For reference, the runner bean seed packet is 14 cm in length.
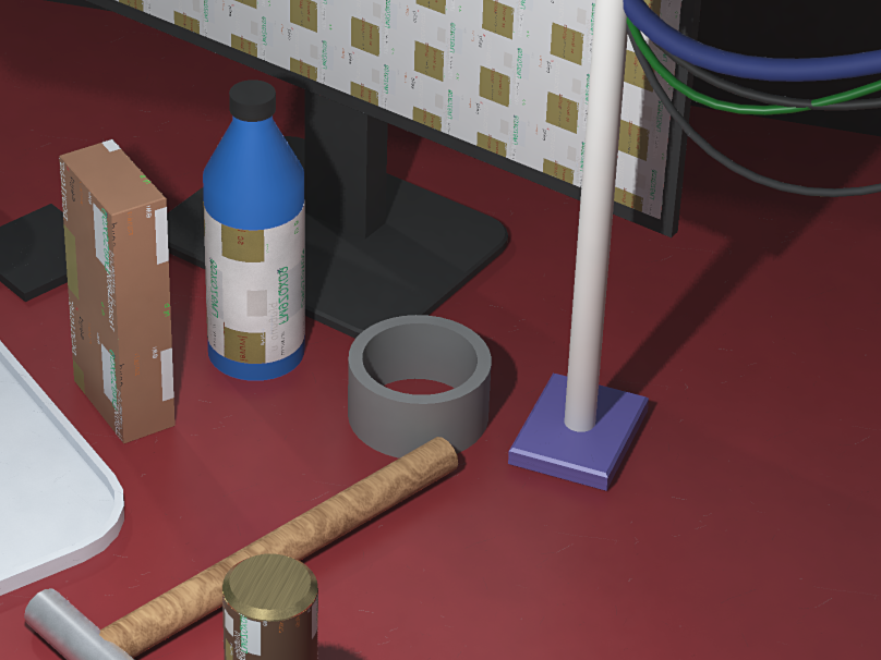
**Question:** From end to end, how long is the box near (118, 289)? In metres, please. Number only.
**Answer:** 0.2

